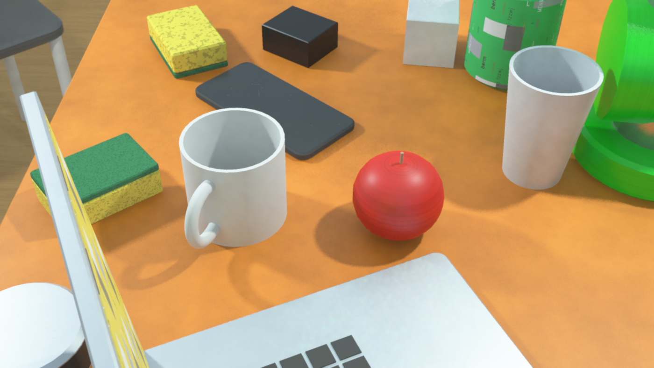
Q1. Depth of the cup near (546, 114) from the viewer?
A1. I'd say 24 inches.

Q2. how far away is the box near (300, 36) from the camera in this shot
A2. The camera is 31.6 inches from the box near (300, 36).

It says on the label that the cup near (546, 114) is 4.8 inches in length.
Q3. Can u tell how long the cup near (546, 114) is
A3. The stated value is 4.8 inches.

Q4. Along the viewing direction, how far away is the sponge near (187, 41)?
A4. Depth: 31.6 inches.

